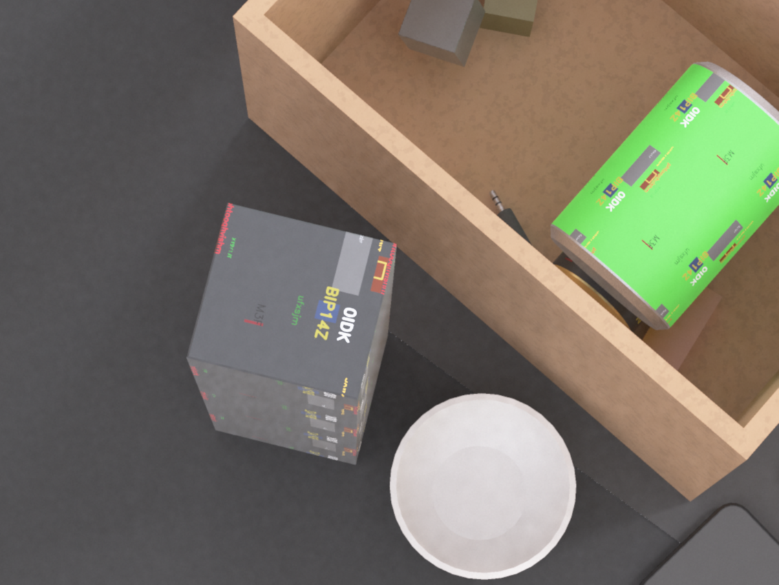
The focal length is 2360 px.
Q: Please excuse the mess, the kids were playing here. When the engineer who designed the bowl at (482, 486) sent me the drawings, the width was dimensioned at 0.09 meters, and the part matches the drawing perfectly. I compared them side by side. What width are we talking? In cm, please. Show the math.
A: Physical size = 9.0 cm (from the question)
Answer: 9.0 cm
